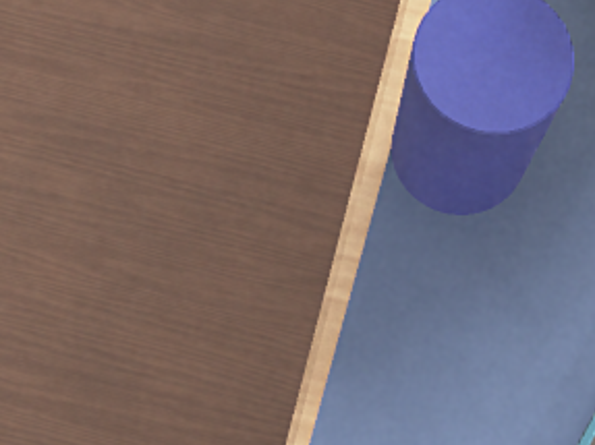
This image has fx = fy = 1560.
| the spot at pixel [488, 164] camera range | 13.4 in |
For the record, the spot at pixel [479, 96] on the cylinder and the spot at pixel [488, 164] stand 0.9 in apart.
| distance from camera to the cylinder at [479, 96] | 12 in |
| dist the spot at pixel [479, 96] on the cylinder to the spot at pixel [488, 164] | 0.9 in |
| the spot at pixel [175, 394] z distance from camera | 41 in |
